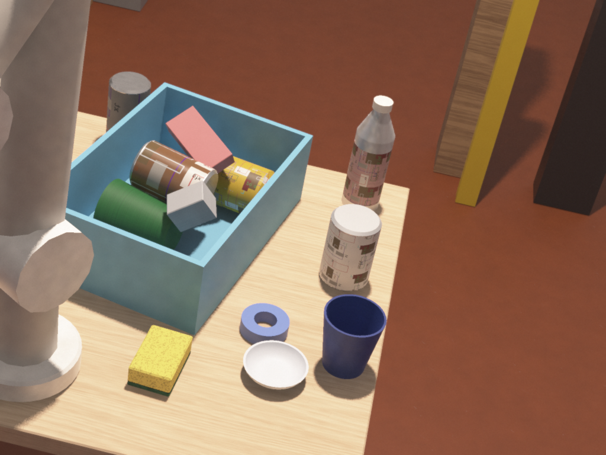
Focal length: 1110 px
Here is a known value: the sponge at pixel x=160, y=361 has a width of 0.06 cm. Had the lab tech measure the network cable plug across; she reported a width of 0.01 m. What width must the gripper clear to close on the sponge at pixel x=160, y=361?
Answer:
0.06 cm can't be right. It looks like about 0.06 m.
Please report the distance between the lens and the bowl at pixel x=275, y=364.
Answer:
1.47 m
